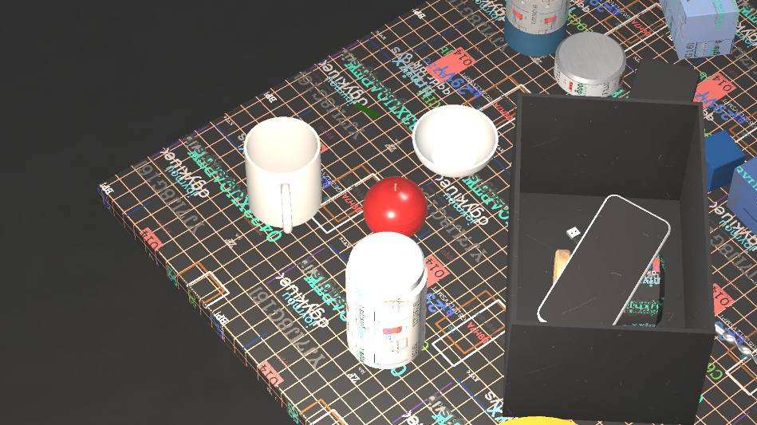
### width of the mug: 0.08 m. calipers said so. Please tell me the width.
0.08 m

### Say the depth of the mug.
2.14 m from the camera.

